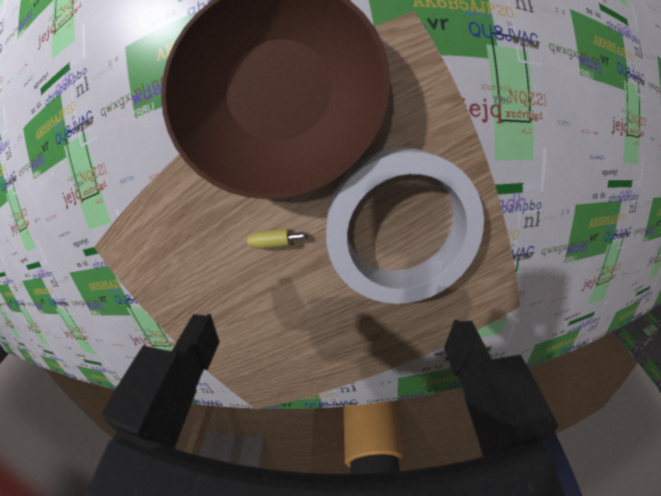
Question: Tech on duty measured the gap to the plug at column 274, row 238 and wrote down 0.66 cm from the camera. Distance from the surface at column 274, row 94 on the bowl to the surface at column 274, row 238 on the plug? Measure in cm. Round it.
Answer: 9 cm

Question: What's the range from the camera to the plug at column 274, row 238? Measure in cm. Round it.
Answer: About 18 cm, going by the photo. Is 0.66 cm a typo?

